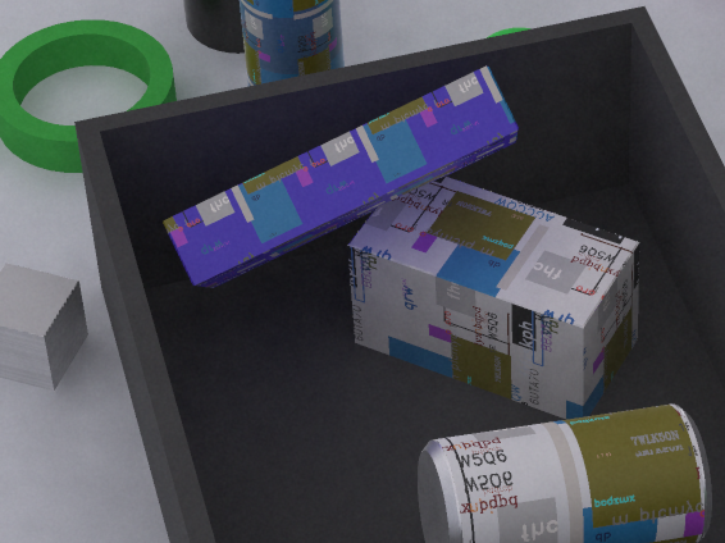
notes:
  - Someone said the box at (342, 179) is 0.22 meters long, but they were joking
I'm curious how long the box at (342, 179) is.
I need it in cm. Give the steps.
Distance from the camera ≈ 141.5 cm
Edge pixels: (180, 258), (505, 102)
Size in the image = sqrt((505 - 180)^2 + (258 - 102)^2) = 361 px
Focal length ≈ 2940 px
True size = distance from the camera * size in the image / focal length = 141.5 * 361 / 2940 = 17.4 cm
